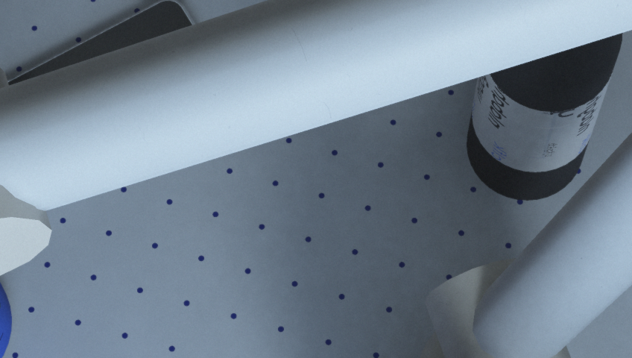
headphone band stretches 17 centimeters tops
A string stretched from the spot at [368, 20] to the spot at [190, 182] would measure 44 centimeters.
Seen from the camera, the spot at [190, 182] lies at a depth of 98 centimeters.
